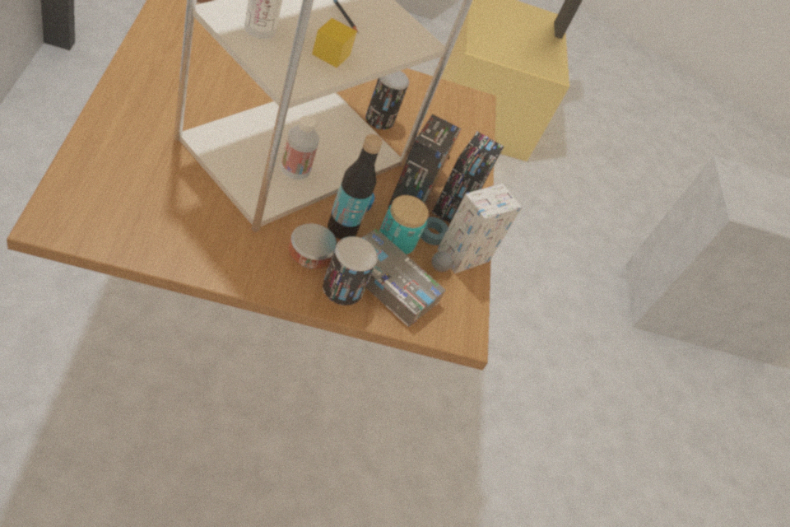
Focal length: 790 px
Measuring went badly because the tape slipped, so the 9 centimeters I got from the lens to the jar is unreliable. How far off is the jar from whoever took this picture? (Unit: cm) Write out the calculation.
True span ≈ 7.3 cm
Edge pixels: (386, 214), (422, 231)
Span in the image = √((422 − 386)² + (231 − 214)²) = 40 px
Depth = focal length × true span ÷ span in the image = 790 × 7.3 ÷ 40 = 144.2 cm
